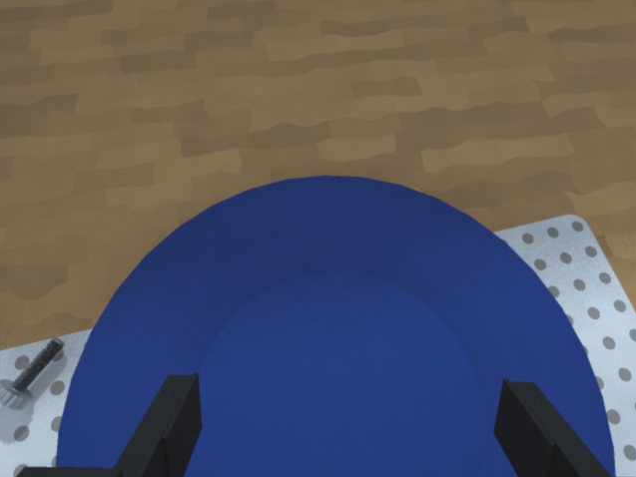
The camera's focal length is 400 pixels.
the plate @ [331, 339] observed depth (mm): 178
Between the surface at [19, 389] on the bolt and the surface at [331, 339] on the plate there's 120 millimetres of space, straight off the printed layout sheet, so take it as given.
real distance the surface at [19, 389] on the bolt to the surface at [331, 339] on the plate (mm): 120
